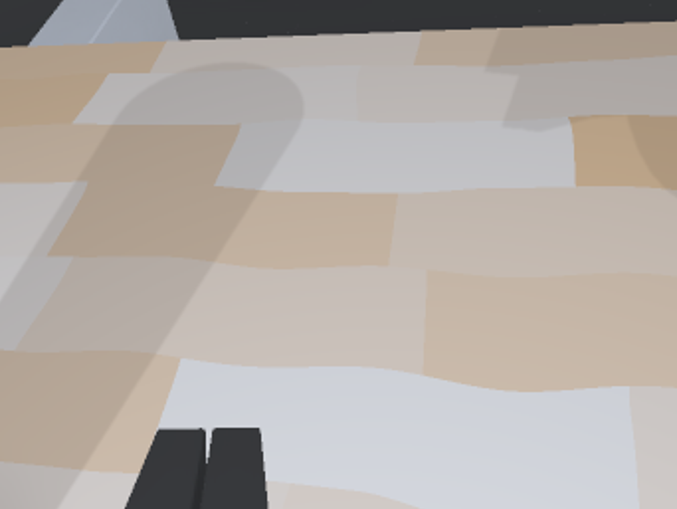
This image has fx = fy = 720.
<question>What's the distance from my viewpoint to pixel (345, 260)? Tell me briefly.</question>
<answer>Depth: 270 mm.</answer>
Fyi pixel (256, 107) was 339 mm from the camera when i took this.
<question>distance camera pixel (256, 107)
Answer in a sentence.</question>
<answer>It's 339 mm away.</answer>
